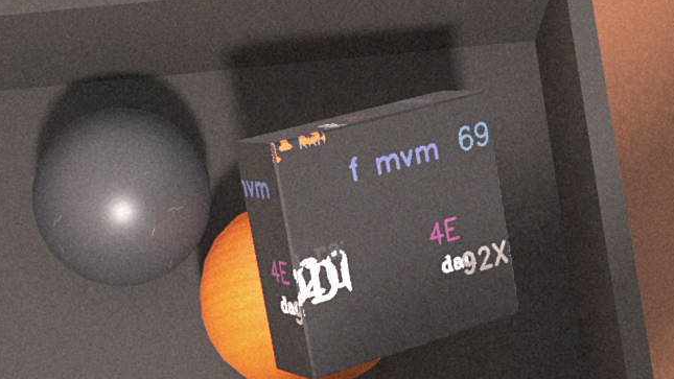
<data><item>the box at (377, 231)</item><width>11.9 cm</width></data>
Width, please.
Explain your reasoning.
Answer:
Physical size ≈ 11.9 cm (from the question)
There's nothing to calculate: the width is 11.9 cm.
